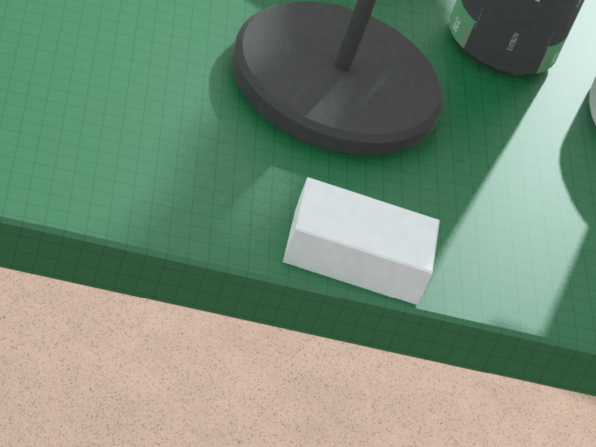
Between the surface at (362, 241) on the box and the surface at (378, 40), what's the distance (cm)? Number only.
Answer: 16.7
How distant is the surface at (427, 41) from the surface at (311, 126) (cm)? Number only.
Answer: 13
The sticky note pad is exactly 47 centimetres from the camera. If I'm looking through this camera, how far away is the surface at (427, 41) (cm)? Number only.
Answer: 101.1
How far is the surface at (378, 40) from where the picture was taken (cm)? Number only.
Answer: 97.3
